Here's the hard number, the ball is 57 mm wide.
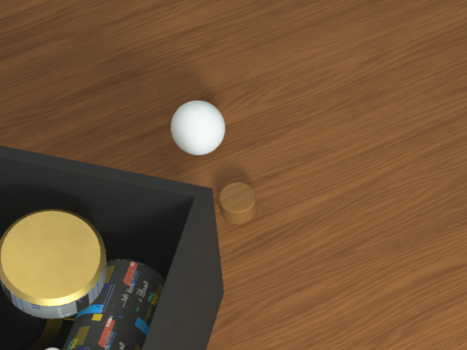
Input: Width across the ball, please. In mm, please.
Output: 57 mm
